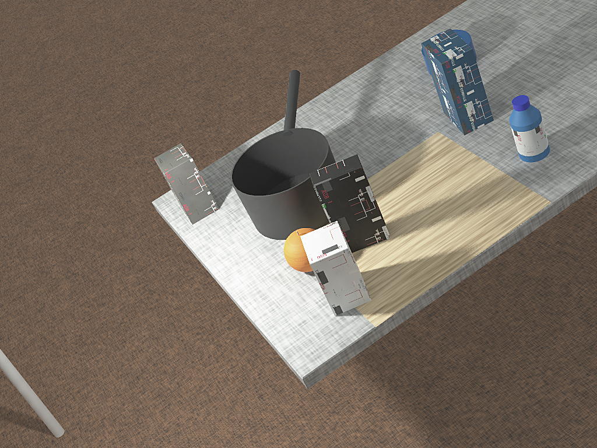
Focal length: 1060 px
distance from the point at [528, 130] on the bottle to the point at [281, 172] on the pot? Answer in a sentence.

The 3D distance between the point at [528, 130] on the bottle and the point at [281, 172] on the pot comes to 1.7 feet.

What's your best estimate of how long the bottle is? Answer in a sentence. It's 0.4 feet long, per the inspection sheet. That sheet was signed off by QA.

The overall length of the bottle works out to 0.4 feet.

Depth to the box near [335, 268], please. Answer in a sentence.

Seen from the camera, the box near [335, 268] lies at a depth of 5.4 feet.

